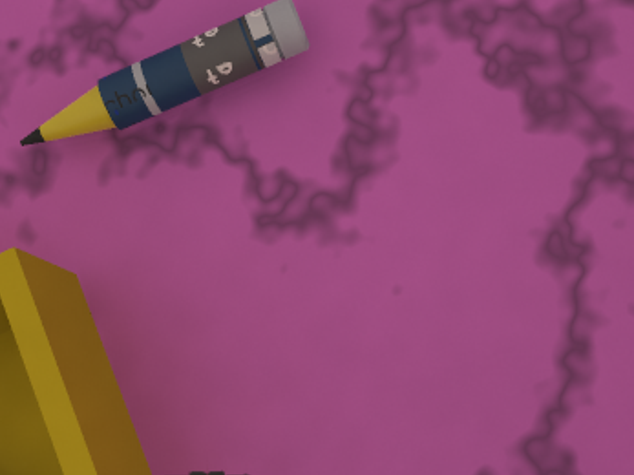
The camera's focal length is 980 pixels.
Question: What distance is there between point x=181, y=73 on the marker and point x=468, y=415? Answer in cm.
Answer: 11.9 centimetres

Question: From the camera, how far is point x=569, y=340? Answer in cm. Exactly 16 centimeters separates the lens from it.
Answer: It's 16 centimetres away.

